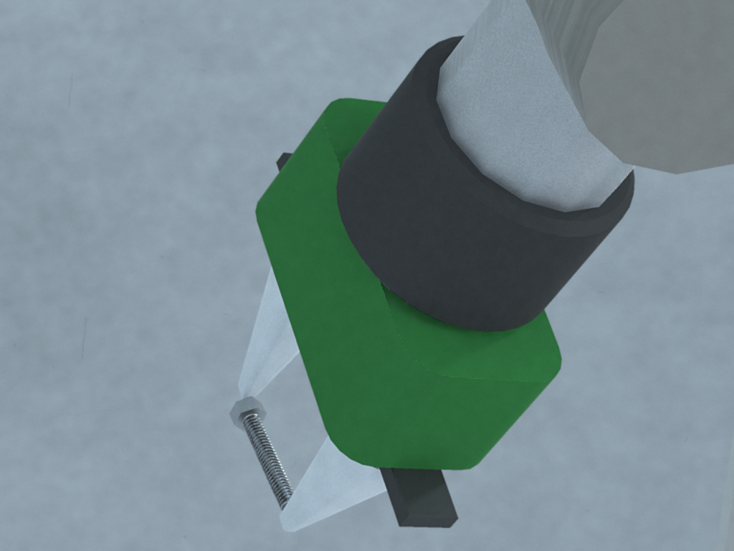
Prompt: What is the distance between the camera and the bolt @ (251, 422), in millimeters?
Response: Along the camera's viewing axis, the bolt @ (251, 422) is 956 millimetres out.

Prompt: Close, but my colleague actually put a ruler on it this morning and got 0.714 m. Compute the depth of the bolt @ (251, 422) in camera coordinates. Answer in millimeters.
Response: The distance between the lens and the bolt @ (251, 422) is 714 millimetres.

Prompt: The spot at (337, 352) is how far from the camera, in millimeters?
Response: The z-distance from the camera to the spot at (337, 352) is 649 millimetres.

